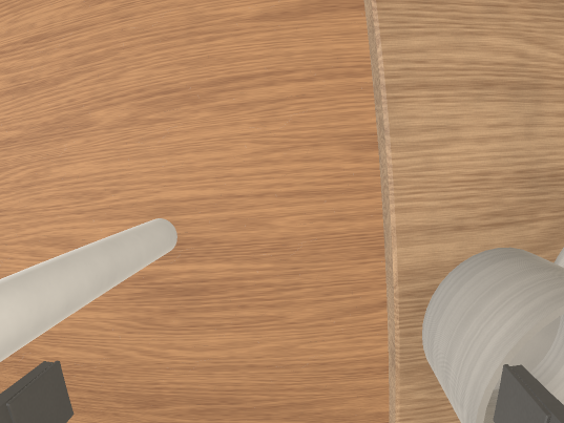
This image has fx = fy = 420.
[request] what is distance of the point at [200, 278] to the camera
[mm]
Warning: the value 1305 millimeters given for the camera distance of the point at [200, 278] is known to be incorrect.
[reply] 1038
